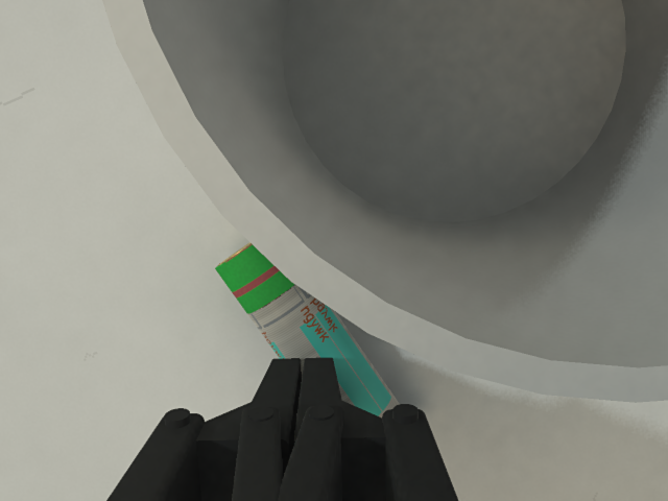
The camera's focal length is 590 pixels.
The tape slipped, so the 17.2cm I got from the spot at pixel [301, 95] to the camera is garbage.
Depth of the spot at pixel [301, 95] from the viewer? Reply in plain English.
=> The distance between the lens and the spot at pixel [301, 95] is 14.4cm.
